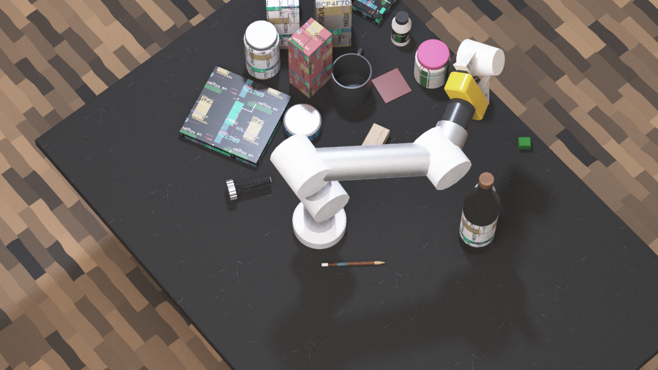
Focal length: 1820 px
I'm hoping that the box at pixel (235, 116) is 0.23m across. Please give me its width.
0.19m
